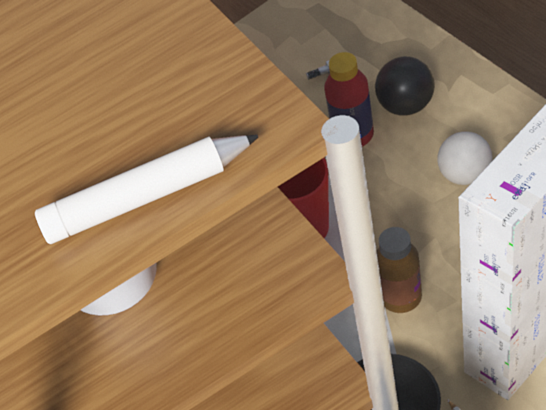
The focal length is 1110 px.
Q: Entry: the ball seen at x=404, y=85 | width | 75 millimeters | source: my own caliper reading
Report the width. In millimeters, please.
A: 75
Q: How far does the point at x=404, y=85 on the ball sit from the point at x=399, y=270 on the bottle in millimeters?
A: 300
